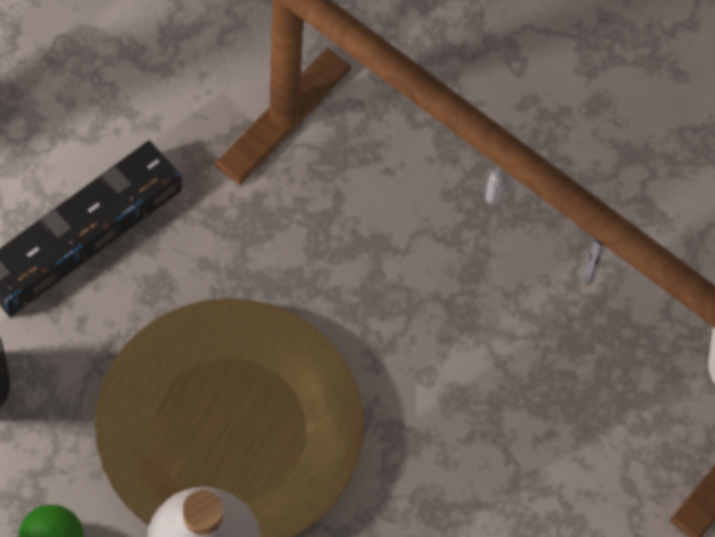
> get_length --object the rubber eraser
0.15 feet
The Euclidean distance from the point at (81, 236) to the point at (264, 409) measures 0.7 feet.
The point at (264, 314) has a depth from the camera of 7.5 feet.
